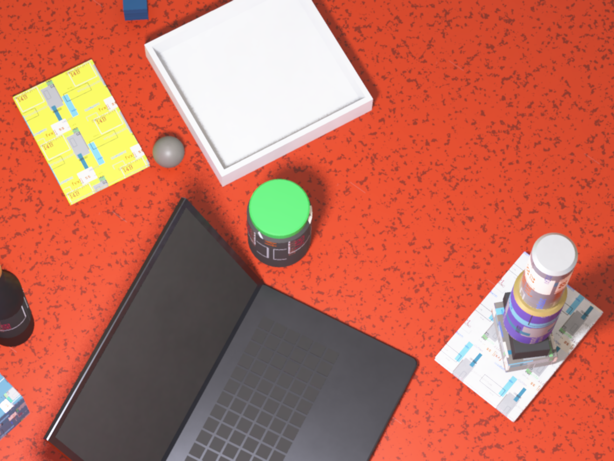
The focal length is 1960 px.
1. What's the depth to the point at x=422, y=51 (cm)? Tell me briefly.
The distance between the lens and the point at x=422, y=51 is 271 centimetres.
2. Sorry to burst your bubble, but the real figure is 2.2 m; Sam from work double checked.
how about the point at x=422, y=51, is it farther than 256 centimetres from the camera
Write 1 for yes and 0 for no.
0
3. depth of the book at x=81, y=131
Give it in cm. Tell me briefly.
The distance from the camera to the book at x=81, y=131 is 215 centimetres.
